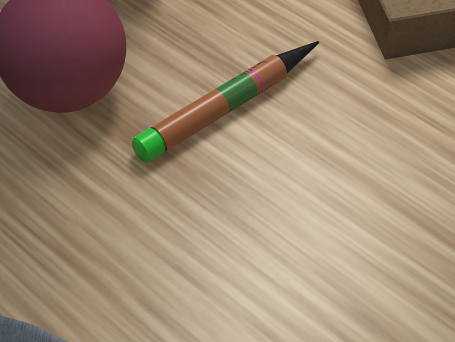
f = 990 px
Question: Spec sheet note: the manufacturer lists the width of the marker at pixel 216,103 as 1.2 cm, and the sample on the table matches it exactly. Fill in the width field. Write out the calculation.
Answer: Real size ~ 1.2 cm (from the question)
Answer: 1.2 cm
